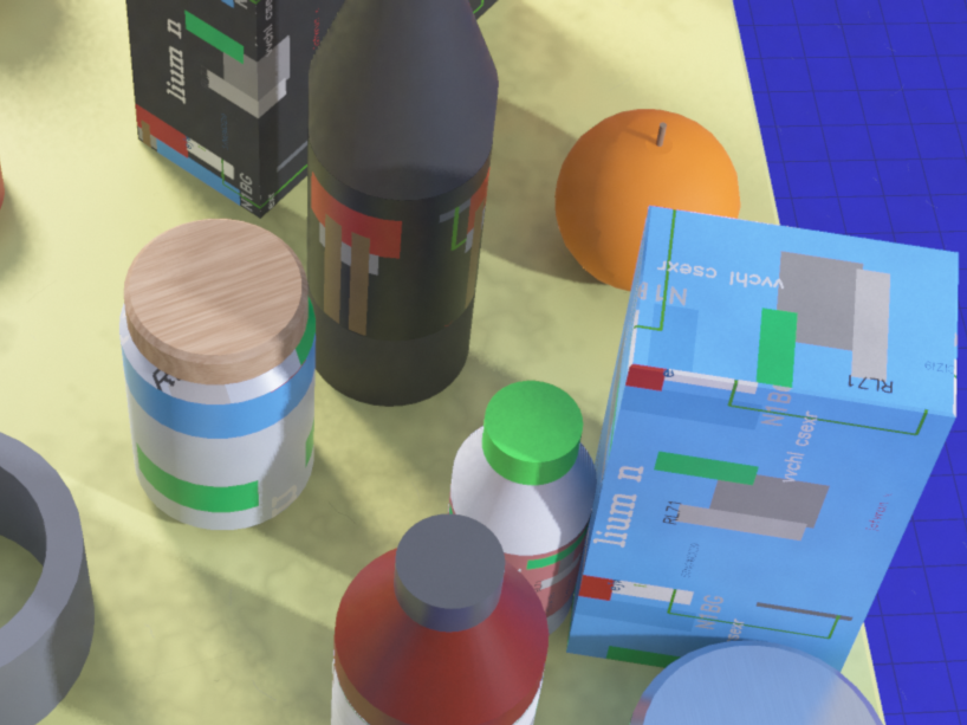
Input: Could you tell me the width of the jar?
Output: 6 centimetres
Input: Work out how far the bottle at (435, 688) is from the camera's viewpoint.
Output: 59.6 centimetres
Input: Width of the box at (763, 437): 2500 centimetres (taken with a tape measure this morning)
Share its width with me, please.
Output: That 2500 centimetres doesn't fit this picture. I'd estimate 9.4 centimetres.
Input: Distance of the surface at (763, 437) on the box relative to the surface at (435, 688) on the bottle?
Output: 11.6 centimetres
